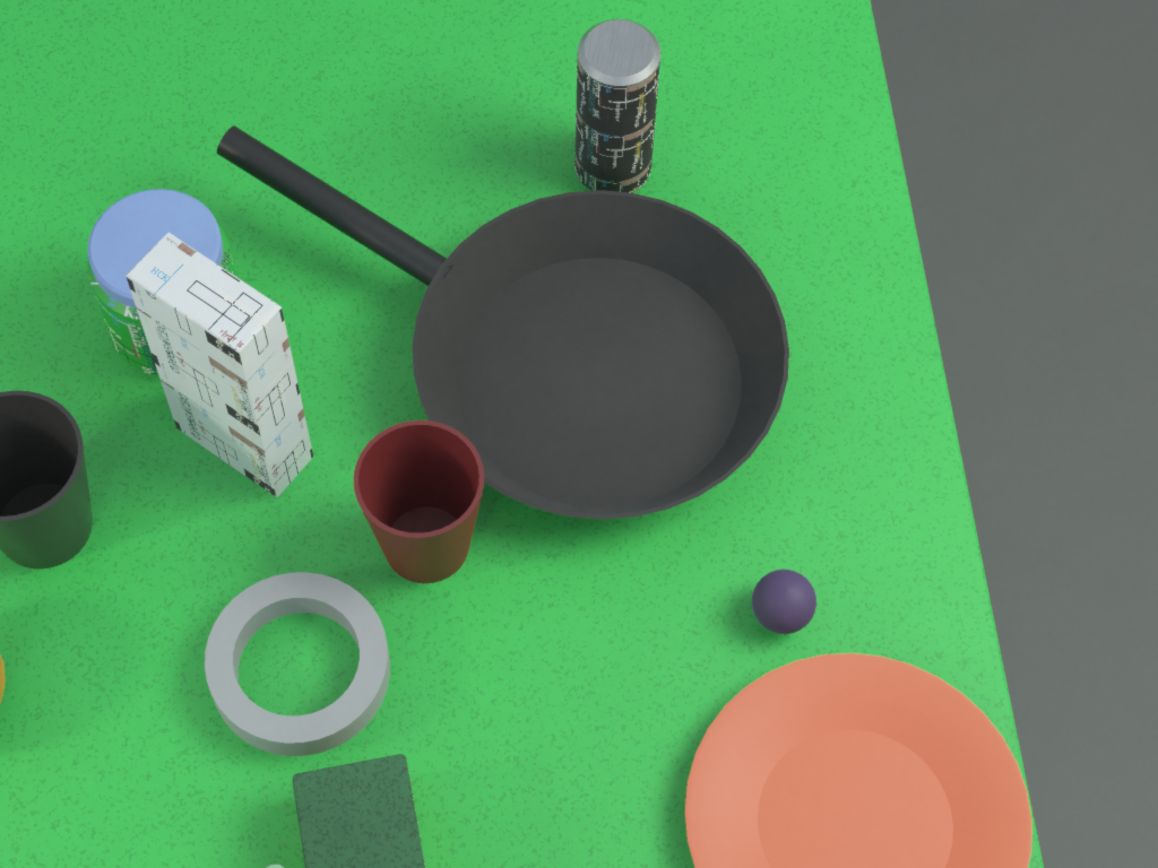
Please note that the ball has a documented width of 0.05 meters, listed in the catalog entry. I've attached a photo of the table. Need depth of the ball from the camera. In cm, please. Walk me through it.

Real size = 5.0 cm (as stated)
Edge pixels: (752, 601), (815, 601)
Apparent size = 815 − 752 = 63 px
Focal length ≈ 2120 px
Depth = focal length × real size / apparent size = 2120 × 5.0 / 63 = 168.3 cm
